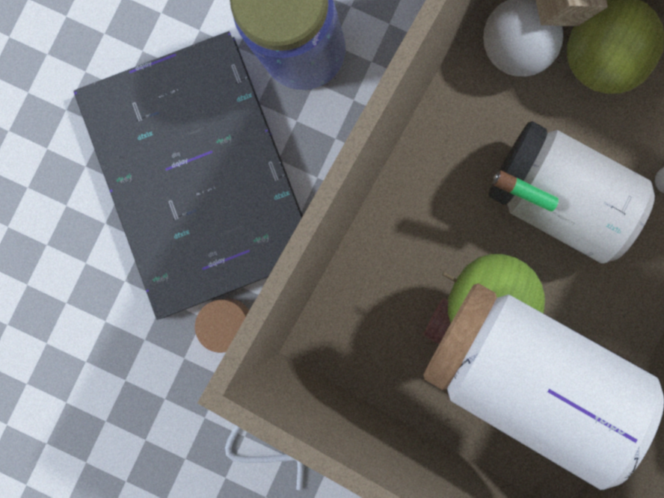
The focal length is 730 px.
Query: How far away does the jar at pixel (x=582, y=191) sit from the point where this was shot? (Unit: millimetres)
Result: 483 millimetres.
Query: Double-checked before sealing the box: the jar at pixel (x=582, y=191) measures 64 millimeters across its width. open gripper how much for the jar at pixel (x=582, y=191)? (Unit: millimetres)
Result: 64 millimetres.
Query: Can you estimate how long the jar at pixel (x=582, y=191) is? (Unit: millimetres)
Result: 99 millimetres.
